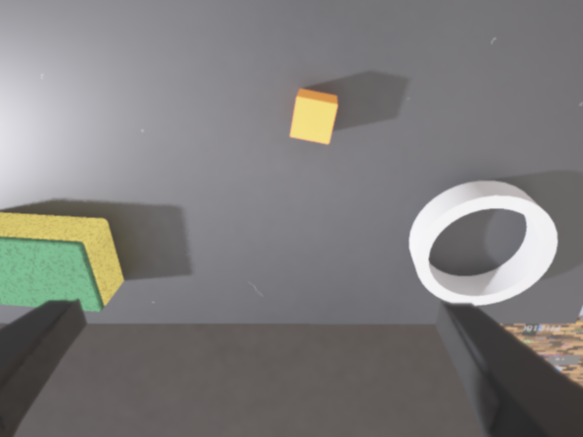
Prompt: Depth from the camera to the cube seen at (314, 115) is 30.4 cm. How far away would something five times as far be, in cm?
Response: 152

